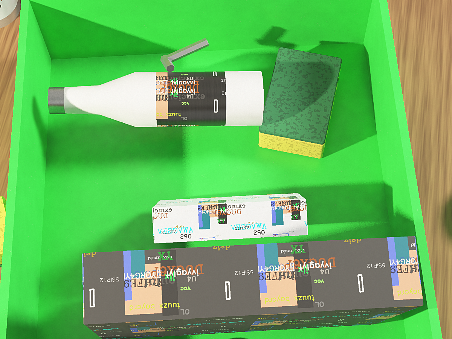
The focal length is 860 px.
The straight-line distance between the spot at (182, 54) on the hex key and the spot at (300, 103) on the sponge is 5.6 inches.
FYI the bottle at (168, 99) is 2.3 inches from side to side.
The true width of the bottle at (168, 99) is 2.3 inches.
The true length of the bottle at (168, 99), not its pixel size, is 9 inches.
